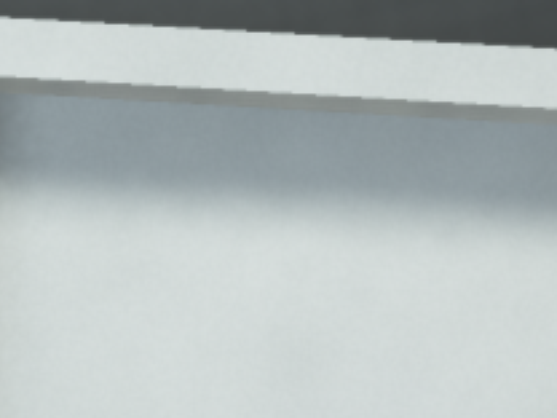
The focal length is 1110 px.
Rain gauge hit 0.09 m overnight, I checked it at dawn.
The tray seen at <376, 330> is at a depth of 0.17 m.
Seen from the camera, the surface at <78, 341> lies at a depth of 0.18 m.
